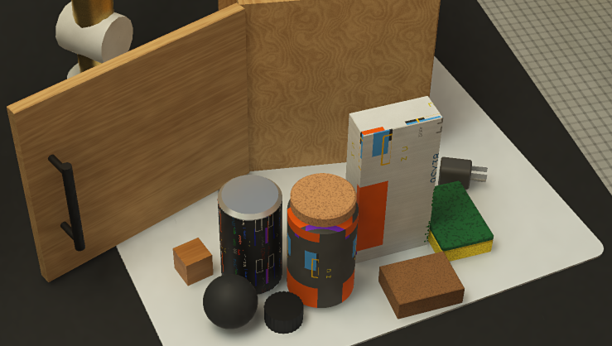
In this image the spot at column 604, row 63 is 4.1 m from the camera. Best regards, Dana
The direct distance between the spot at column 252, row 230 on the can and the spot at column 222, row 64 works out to 0.26 m.
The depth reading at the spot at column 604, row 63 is 4.1 m.
